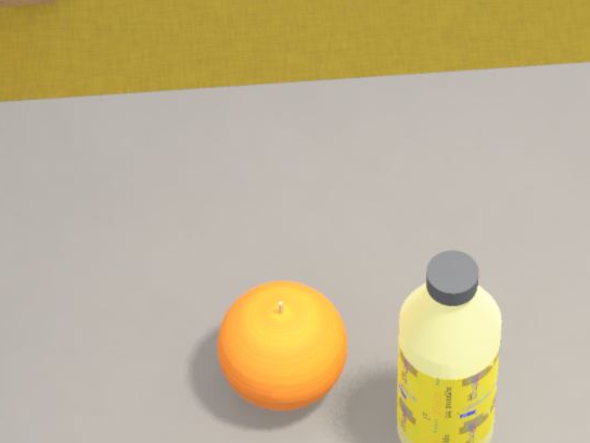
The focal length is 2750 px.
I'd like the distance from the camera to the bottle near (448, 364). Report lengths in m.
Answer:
1.59 m.
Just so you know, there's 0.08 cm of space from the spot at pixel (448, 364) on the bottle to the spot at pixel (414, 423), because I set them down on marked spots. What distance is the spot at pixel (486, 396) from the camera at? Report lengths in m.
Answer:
1.64 m.
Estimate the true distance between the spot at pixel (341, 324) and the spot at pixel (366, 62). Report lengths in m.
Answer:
1.35 m.
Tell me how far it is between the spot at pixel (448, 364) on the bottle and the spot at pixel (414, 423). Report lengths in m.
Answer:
It looks closer to 0.08 m, so I'd double-check that 0.08 cm.
